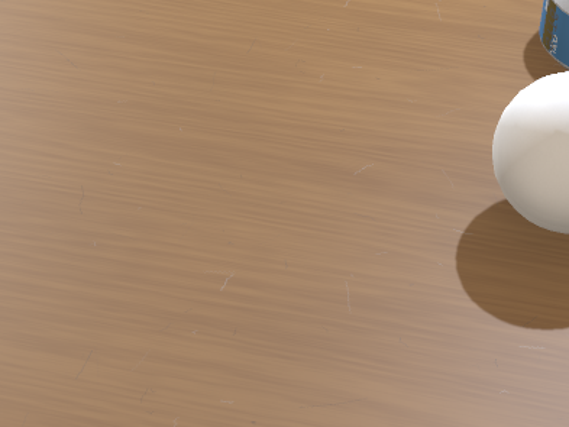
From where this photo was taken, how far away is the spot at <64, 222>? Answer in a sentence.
It's 21.7 inches away.
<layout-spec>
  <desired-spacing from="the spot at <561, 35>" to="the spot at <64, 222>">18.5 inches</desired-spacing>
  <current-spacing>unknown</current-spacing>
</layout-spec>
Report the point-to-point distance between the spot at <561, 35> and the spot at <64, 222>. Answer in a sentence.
They're about 9.8 inches apart.
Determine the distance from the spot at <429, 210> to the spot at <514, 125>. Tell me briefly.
Looks like 2.2 inches.
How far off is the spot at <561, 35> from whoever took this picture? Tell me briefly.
Depth: 25.3 inches.
